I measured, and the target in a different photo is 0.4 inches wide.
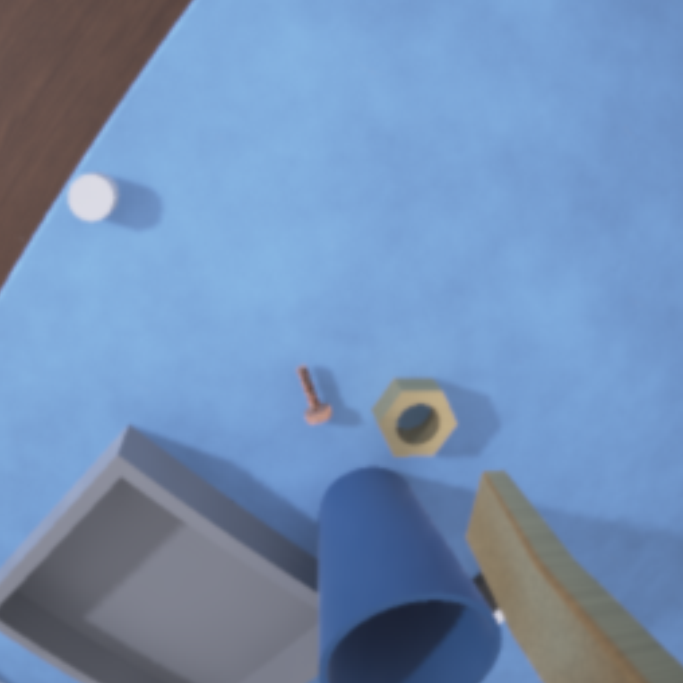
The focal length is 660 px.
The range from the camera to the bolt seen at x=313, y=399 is 11.4 inches.
